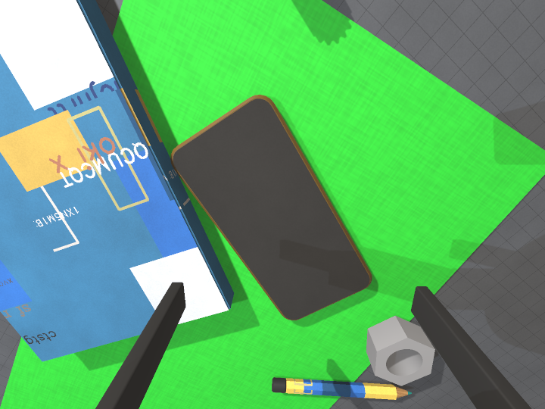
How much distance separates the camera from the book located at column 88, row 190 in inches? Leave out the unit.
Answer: 6
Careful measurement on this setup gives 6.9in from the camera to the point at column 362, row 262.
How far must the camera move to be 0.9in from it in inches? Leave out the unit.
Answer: 6
